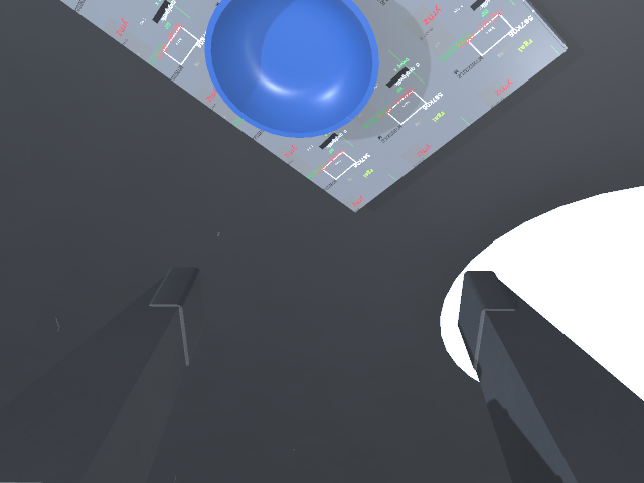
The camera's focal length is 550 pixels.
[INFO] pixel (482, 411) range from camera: 21 inches.
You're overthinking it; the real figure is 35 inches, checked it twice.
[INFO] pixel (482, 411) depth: 35 inches.
